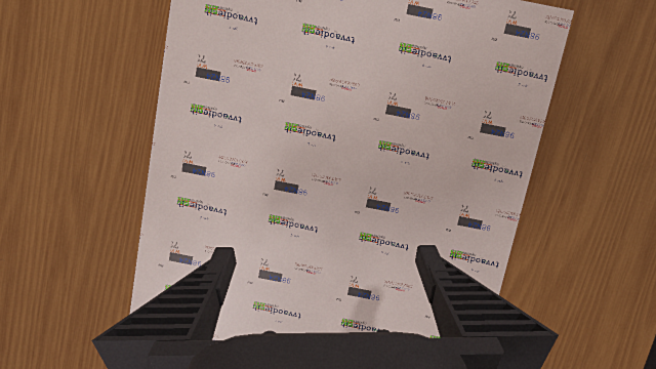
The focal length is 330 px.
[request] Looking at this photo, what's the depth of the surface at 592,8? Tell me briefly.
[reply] 17.3 cm or so.
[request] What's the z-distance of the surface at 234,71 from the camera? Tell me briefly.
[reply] Around 17.9 cm.
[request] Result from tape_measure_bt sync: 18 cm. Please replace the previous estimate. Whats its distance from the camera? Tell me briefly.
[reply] It's 18 cm away.
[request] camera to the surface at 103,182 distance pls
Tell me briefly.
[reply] Depth: 18.8 cm.
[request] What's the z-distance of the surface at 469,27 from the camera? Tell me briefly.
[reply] Depth: 17.6 cm.
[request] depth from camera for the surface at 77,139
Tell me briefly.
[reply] 18.6 cm from the camera.
